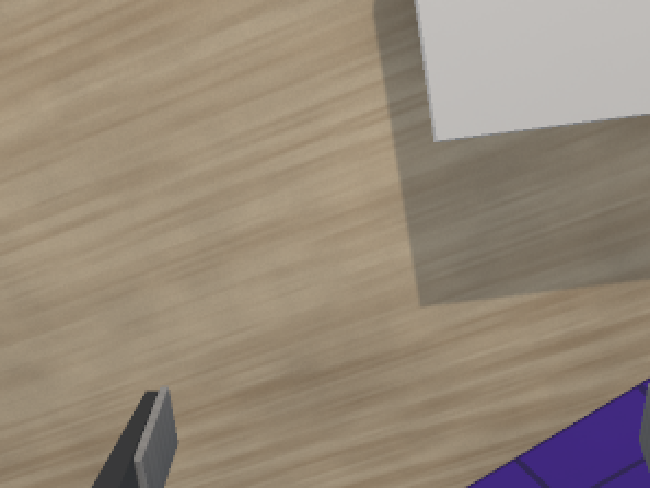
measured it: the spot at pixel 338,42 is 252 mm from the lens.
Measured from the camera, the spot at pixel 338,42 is 252 mm away.
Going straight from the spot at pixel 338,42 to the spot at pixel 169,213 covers 80 mm.
